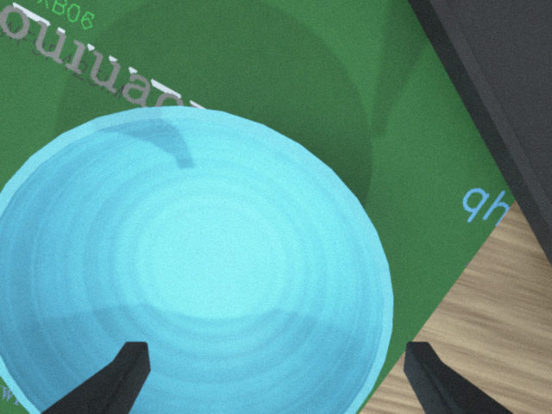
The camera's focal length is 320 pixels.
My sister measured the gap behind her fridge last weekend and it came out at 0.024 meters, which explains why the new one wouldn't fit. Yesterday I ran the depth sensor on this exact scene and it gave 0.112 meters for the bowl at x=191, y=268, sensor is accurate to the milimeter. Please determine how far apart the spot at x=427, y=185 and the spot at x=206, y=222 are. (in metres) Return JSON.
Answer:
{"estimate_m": 0.076}
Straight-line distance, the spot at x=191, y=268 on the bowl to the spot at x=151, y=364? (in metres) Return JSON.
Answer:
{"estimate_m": 0.036}
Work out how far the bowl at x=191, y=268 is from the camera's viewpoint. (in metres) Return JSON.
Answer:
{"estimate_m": 0.112}
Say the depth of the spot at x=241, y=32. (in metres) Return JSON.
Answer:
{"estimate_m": 0.098}
